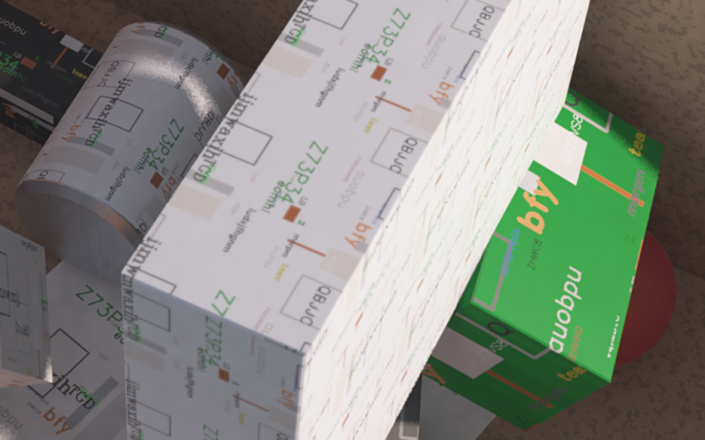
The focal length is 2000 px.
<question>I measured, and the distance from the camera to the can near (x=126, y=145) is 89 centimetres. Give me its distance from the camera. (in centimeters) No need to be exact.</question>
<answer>89 centimetres</answer>
